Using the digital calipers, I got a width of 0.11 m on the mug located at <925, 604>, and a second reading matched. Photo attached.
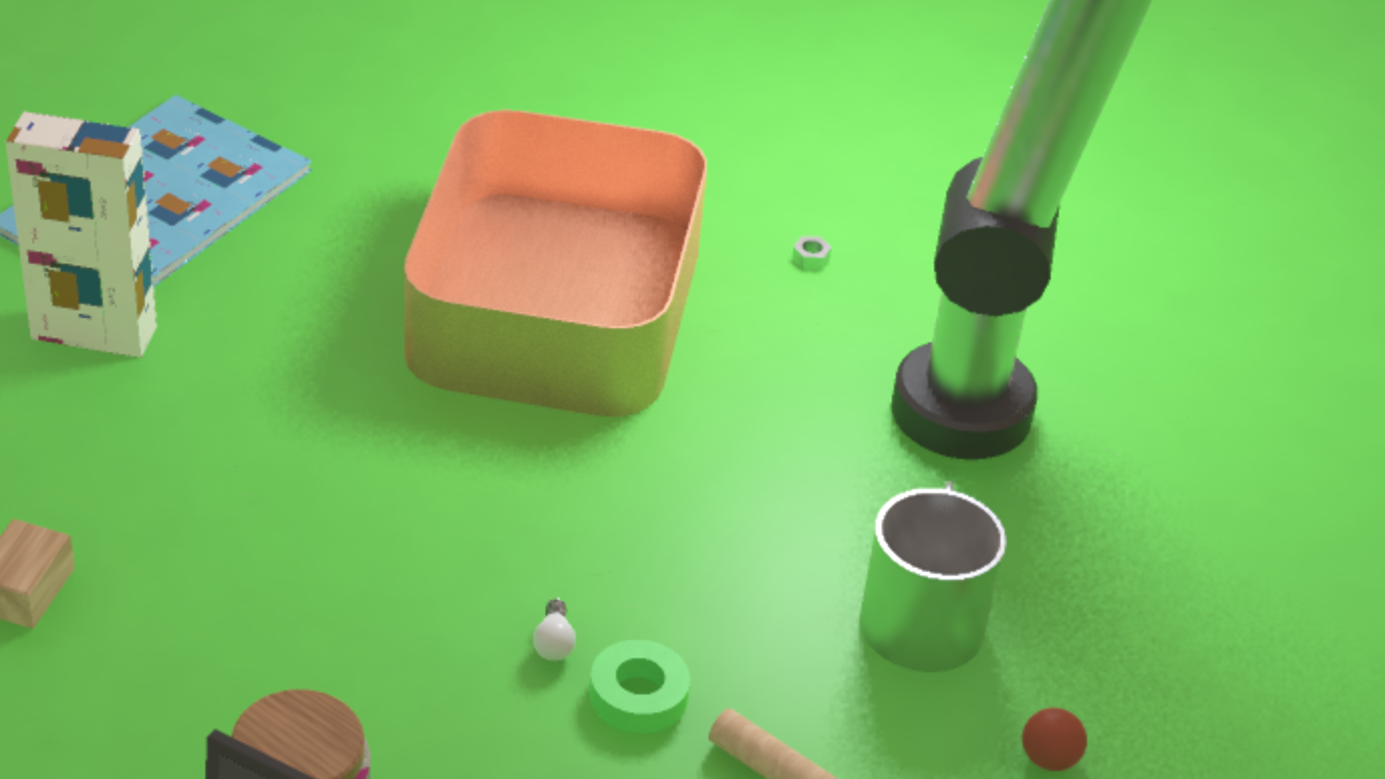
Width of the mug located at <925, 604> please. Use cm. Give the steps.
True span ≈ 11.0 cm (your figure)
There's nothing to calculate: the width is 11.0 cm.
